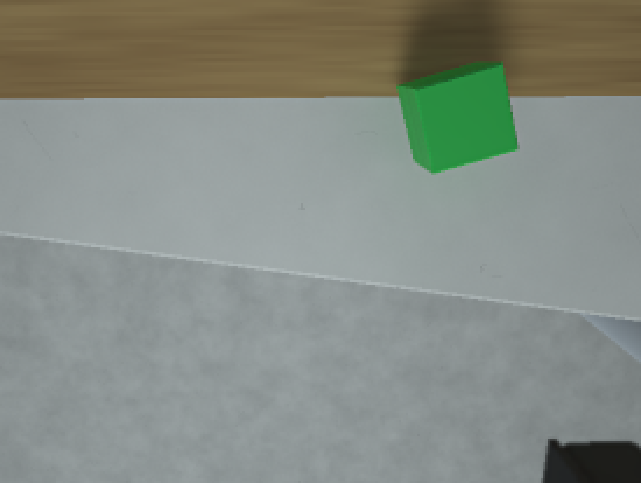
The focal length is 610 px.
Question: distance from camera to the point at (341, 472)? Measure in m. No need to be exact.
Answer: 1.34 m

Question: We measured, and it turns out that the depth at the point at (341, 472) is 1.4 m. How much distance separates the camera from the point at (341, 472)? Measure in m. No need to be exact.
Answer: 1.4 m

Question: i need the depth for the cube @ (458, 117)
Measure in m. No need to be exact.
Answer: 0.22 m

